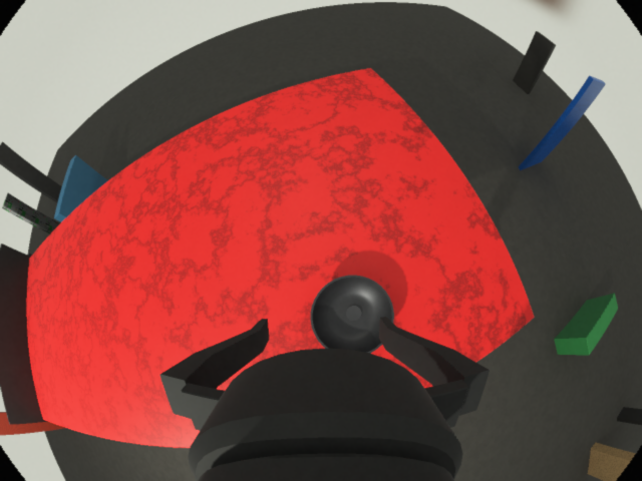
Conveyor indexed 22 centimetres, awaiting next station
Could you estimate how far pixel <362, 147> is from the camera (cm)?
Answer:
42.5
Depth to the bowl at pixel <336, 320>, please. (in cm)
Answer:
32.4
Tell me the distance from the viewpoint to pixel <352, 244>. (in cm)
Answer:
36.4
